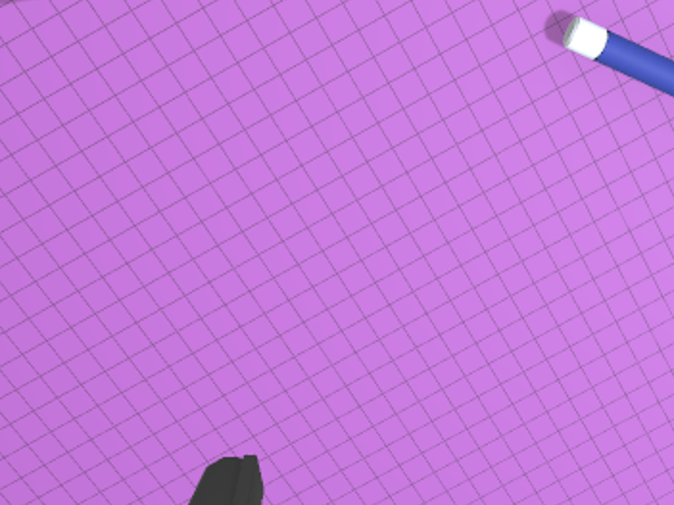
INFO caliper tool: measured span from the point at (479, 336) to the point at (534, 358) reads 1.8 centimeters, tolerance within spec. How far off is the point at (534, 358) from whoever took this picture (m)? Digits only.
0.26
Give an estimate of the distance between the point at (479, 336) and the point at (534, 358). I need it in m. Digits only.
0.018
